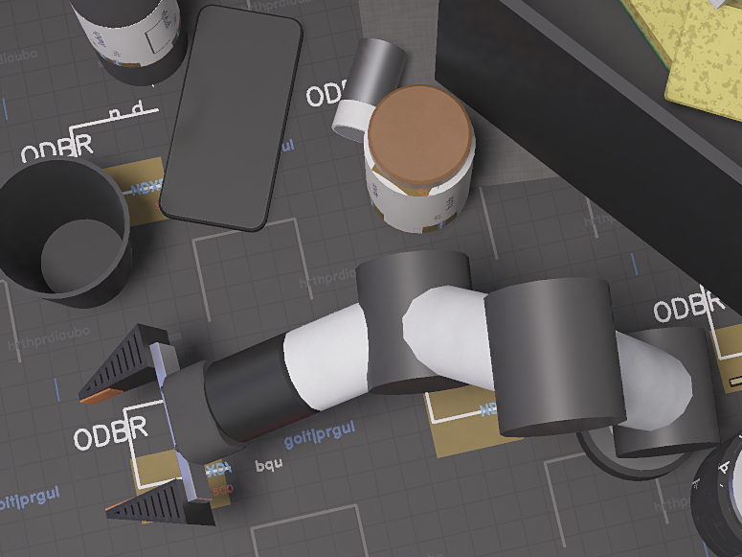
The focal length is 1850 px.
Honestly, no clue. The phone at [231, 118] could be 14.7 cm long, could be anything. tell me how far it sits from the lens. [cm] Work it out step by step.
Physical size: about 14.5 cm
Edge pixels: (210, 224), (252, 11)
Size in pixels = sqrt((252 - 210)^2 + (224 - 11)^2) = 217 px
Distance = focal length * physical size / size in pixels = 1850 * 14.5 / 217 = 123.6 cm
